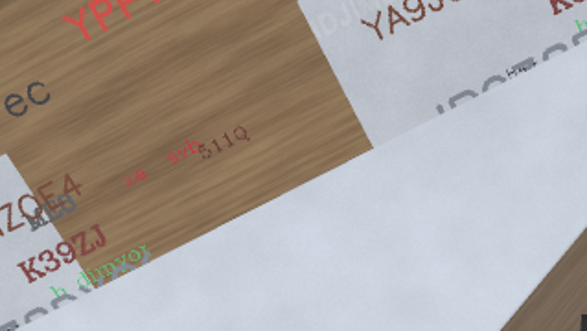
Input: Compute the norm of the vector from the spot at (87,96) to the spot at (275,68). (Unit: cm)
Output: 6.3
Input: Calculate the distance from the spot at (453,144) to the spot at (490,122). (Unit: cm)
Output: 1.5
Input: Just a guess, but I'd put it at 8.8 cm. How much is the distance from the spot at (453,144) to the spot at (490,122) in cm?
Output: 1.5
